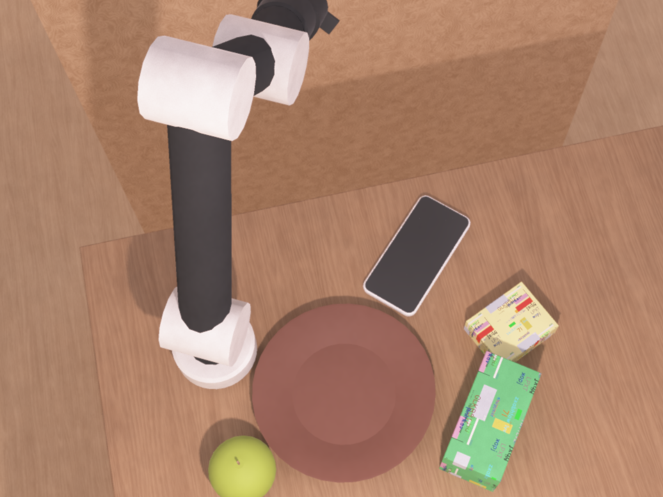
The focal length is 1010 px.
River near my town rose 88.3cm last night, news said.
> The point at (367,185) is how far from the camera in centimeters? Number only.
207.5
